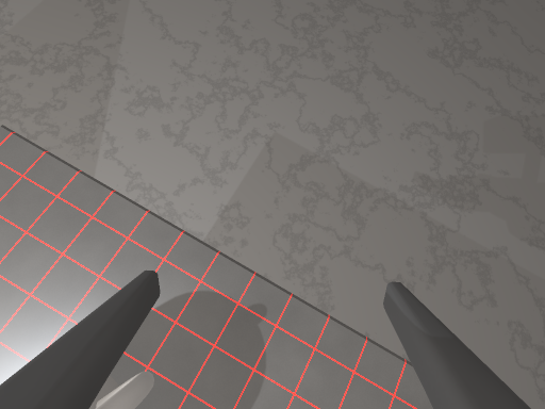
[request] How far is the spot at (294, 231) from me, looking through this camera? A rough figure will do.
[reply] 88 centimetres
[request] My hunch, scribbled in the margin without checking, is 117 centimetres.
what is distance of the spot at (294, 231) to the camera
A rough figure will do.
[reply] 88 centimetres
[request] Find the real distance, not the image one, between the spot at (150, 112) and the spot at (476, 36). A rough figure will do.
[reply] 134 centimetres
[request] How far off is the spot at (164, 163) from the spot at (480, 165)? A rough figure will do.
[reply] 109 centimetres
